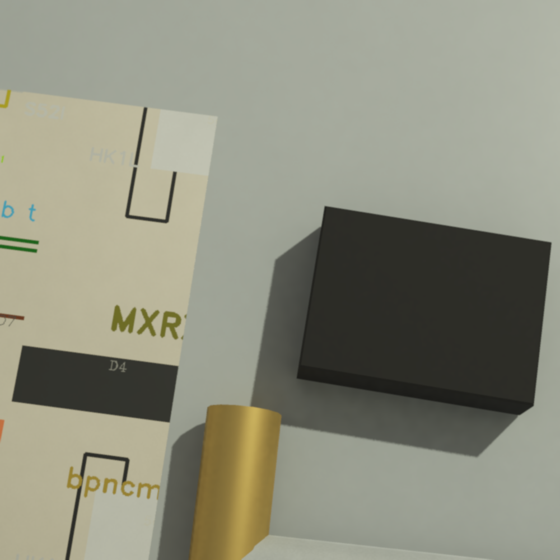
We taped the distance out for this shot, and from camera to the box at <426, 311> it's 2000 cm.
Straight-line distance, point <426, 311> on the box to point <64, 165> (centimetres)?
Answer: 15.4 cm
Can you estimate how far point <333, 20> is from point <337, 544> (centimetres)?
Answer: 21 cm
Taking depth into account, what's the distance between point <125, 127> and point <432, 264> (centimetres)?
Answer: 13.5 cm
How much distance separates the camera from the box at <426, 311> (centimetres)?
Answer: About 41.9 cm, going by the photo. Is 2000 cm a typo?
